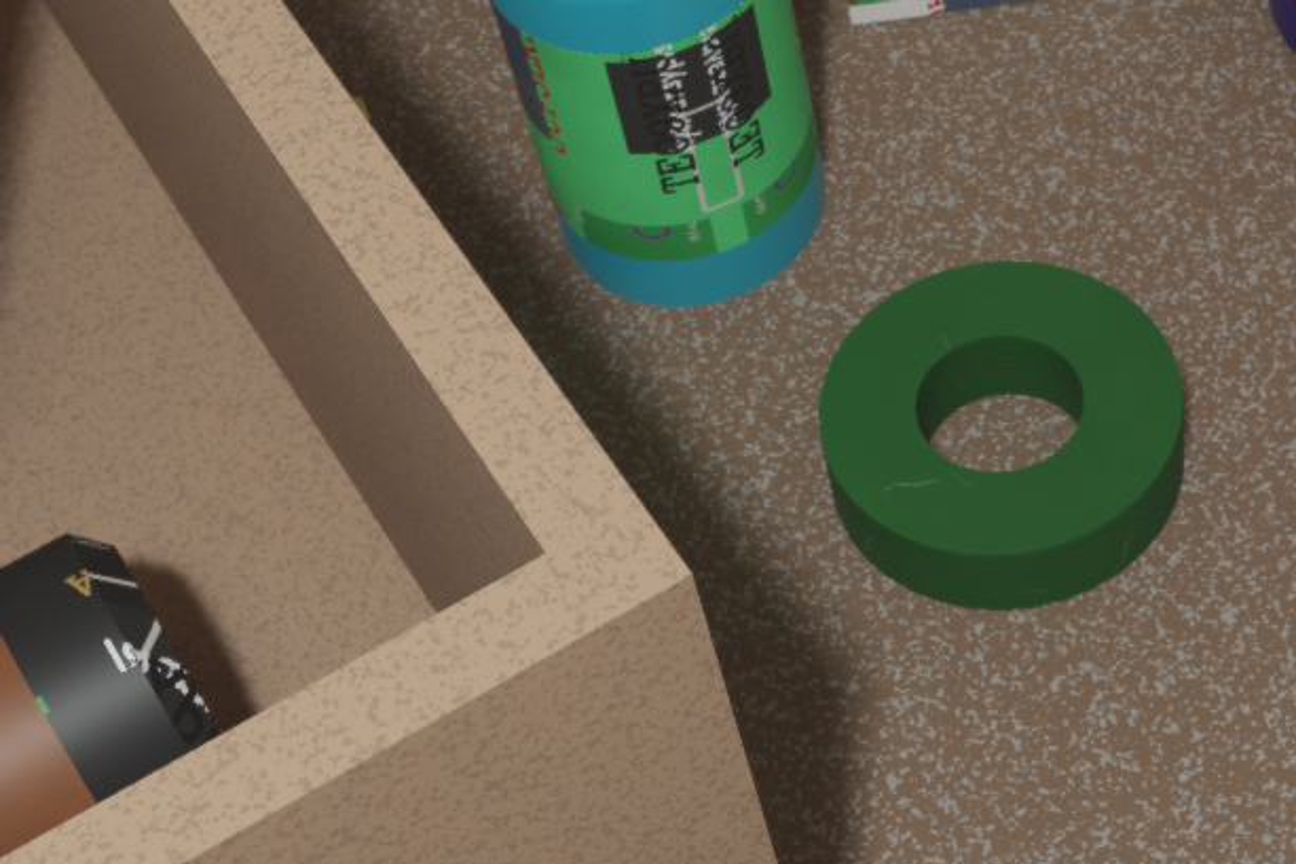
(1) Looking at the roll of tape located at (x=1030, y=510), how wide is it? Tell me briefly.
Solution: The roll of tape located at (x=1030, y=510): about 6.7 centimeters.
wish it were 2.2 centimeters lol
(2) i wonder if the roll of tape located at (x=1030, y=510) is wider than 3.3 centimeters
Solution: yes
